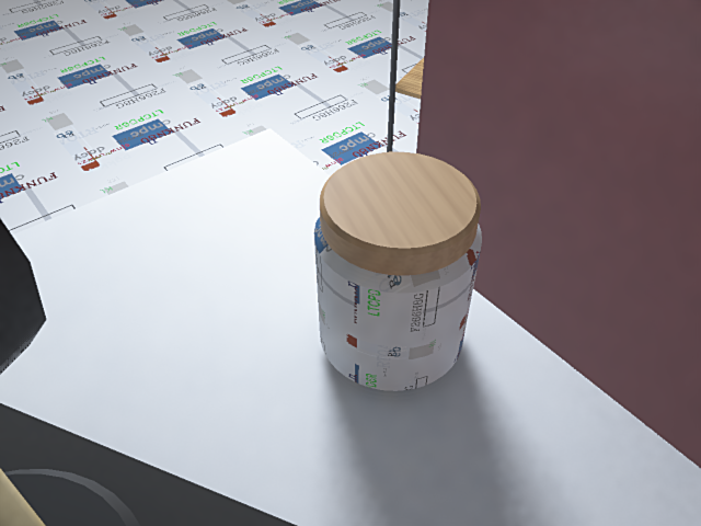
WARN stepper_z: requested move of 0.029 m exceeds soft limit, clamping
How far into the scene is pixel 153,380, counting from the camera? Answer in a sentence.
The depth is 0.317 m.
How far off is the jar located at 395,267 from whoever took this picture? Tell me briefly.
Estimated at 0.252 m.
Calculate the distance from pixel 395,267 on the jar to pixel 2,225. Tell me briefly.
Close to 0.157 m.
